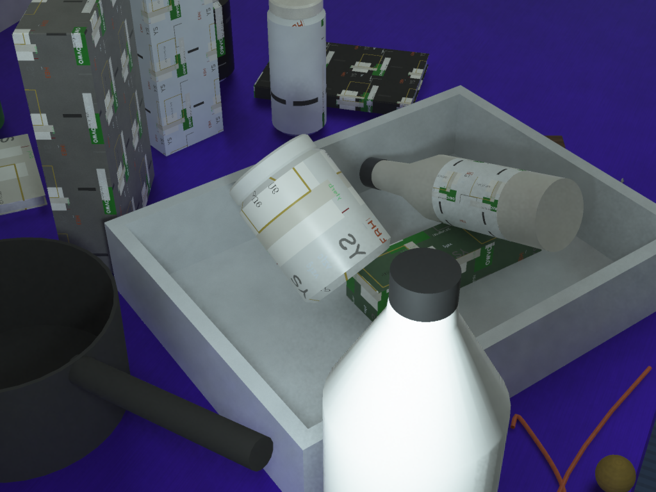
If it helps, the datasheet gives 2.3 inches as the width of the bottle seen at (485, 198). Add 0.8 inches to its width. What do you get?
3.1 inches
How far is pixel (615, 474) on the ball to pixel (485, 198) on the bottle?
9.6 inches
